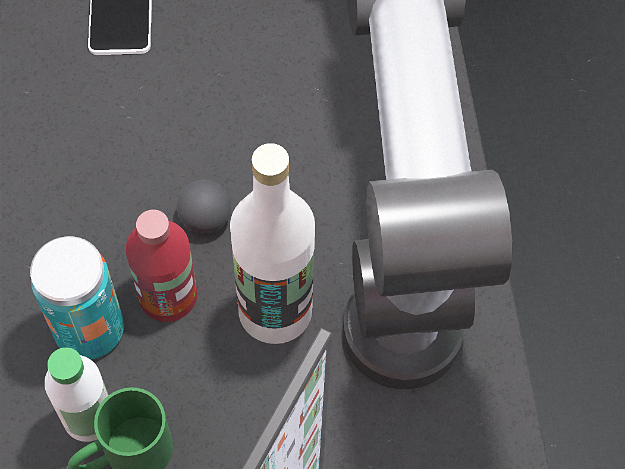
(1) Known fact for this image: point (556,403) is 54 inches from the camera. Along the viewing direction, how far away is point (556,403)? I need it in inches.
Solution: 54 inches
